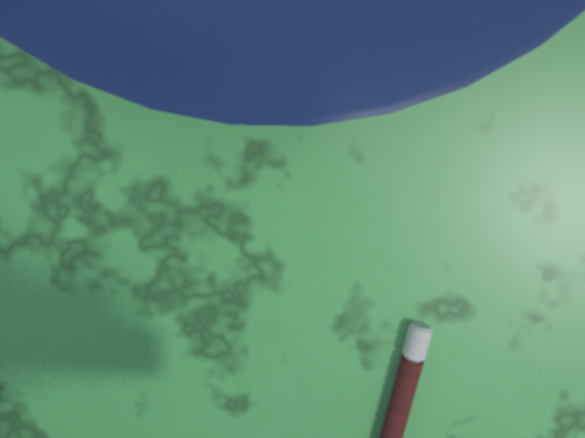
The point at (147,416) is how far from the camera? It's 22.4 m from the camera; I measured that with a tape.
22.4 m can't be right. It looks like about 22.4cm.
